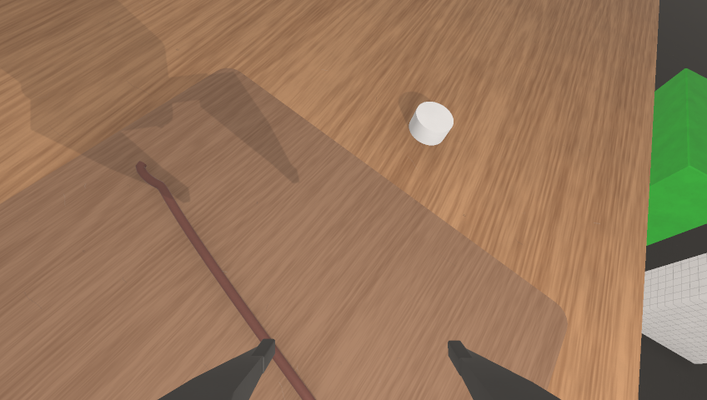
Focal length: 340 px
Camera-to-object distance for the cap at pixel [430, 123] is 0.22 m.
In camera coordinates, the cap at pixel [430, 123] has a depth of 0.22 m.
